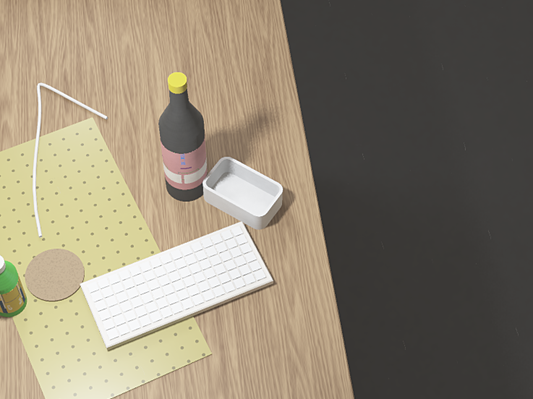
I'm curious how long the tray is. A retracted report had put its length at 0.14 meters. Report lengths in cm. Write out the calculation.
Distance from the camera: about 193.4 cm
Edges: (208, 173), (276, 211)
Apparent size = sqrt((276 - 208)^2 + (211 - 173)^2) = 78 px
Focal length: about 1100 px
True size = distance from the camera * apparent size / focal length = 193.4 * 78 / 1100 = 13.7 cm
